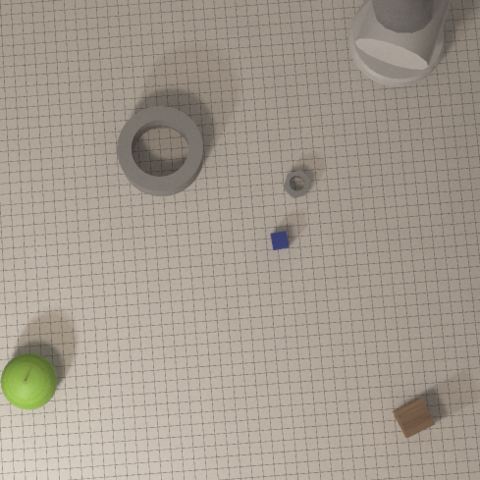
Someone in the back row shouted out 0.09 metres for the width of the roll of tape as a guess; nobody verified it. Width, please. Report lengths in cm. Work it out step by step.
Depth ≈ 215.9 cm
Opposite edges: (117, 151), (203, 151)
Span in pixels = 203 - 117 = 86 px
Focal length ≈ 1640 px
Real span = depth * span in pixels / focal length = 215.9 * 86 / 1640 = 11.3 cm
